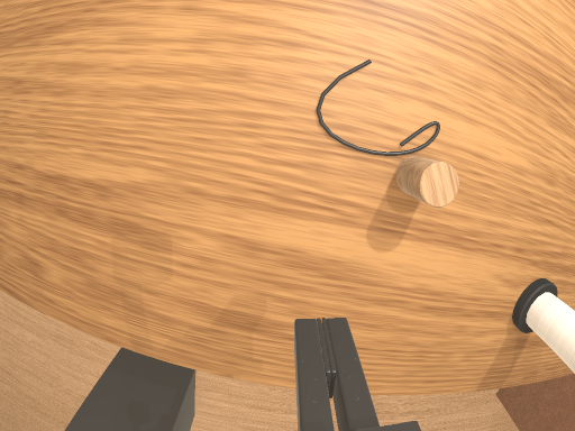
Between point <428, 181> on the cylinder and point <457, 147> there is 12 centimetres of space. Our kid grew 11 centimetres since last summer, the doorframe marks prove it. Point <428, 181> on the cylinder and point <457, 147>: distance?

From what you told me, 12 centimetres.

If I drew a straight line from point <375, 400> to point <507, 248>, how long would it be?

Straight line: 161.3 centimetres.

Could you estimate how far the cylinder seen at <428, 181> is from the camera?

28.5 centimetres.

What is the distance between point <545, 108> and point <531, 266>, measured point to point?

I get 27.4 centimetres.

